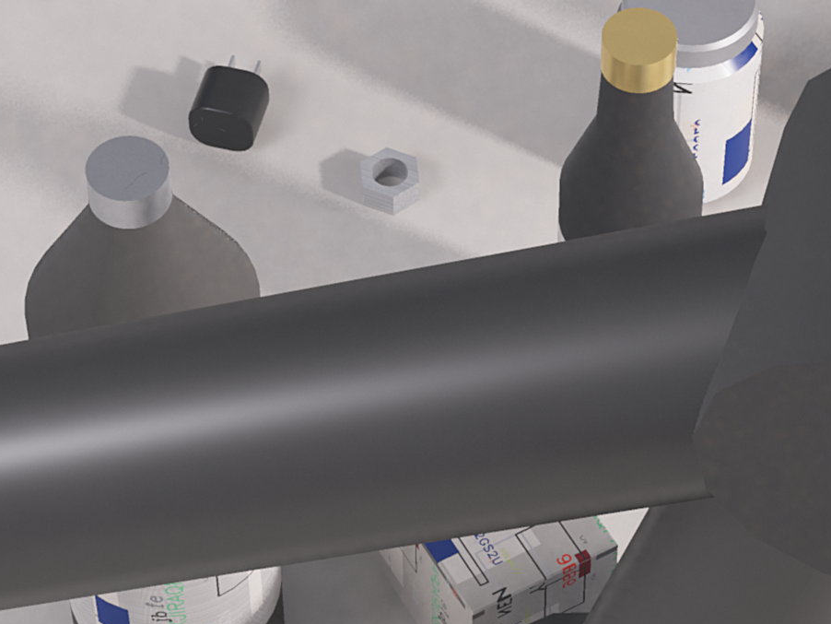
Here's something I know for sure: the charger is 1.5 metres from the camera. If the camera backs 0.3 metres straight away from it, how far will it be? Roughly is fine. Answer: 1.8 metres
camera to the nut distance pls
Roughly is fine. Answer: approx. 1.5 metres
